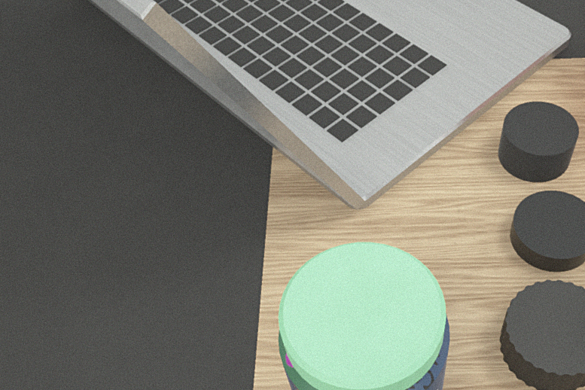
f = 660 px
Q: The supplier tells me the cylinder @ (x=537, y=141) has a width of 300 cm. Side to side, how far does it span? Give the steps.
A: 300 cm can't be right, so I'll go by the picture.
Depth: about 44.4 cm
Endpoints: (501, 132), (573, 150)
Apparent size = sqrt((573 - 501)^2 + (150 - 132)^2) = 74 px
Actual size = depth * apparent size / focal length = 44.4 * 74 / 660 = 5.0 cm
